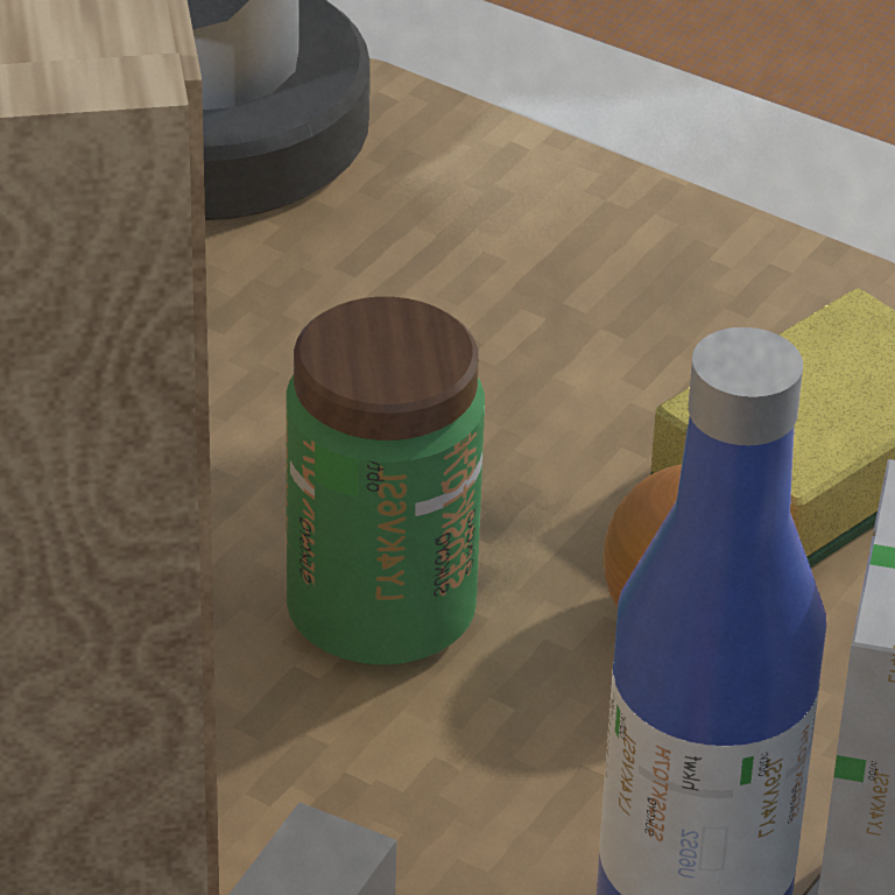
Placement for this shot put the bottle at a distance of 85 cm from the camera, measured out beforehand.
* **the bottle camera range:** 85 cm.
